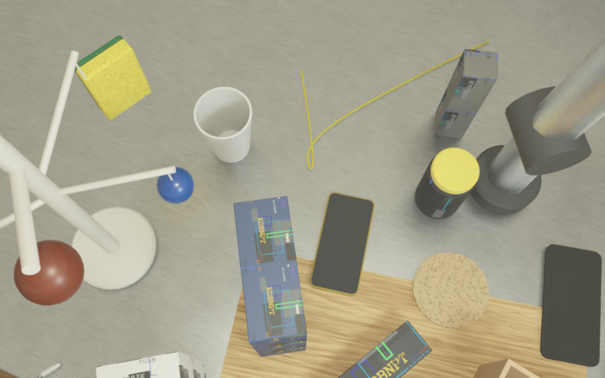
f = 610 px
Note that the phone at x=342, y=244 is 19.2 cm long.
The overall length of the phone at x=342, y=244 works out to 19.2 cm.
